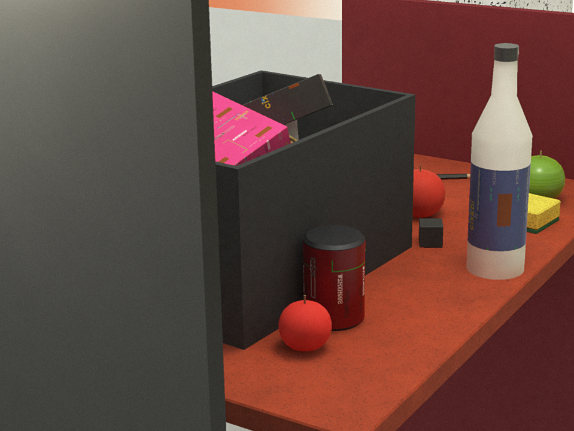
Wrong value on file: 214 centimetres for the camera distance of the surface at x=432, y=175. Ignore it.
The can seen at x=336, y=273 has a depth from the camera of 133.4 centimetres.
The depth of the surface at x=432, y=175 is 169.4 centimetres.
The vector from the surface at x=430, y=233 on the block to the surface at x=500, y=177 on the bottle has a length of 17.8 centimetres.
